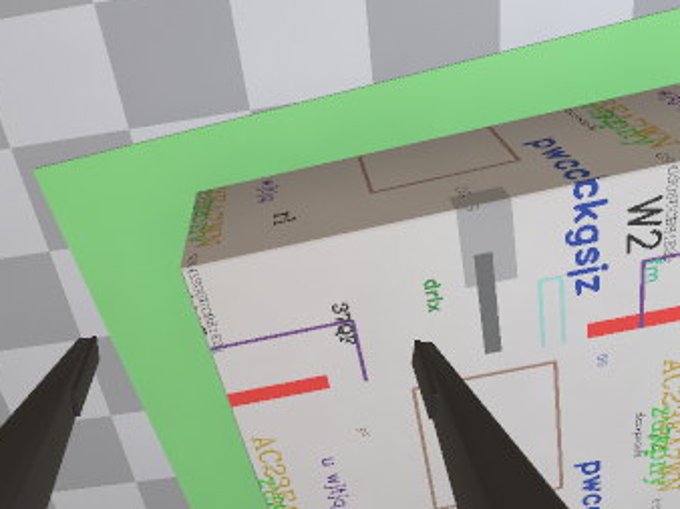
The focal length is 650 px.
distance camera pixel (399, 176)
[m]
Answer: 0.25 m
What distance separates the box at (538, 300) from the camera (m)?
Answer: 0.242 m
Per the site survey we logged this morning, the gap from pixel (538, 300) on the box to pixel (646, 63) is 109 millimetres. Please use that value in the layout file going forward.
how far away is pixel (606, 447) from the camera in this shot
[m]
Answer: 0.285 m
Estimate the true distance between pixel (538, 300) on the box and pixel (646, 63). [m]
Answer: 0.109 m
